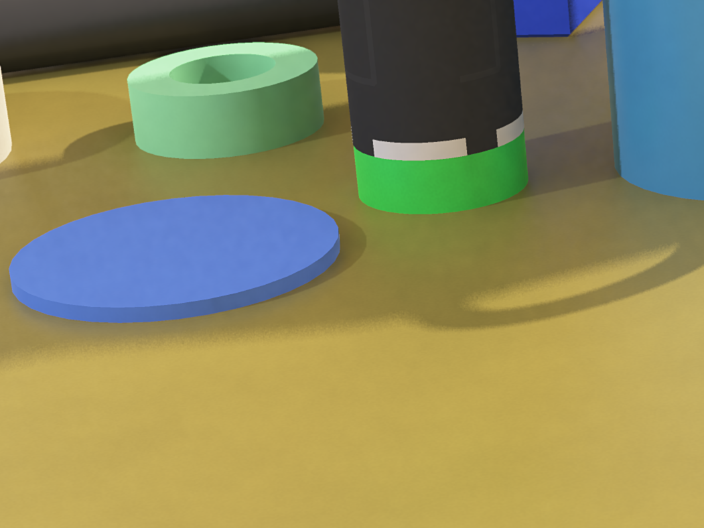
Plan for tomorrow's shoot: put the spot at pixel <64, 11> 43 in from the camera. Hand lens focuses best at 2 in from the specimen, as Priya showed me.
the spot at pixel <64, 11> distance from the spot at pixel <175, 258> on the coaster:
8.7 in
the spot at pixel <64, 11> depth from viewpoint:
35.2 in
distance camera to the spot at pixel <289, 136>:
31.3 in
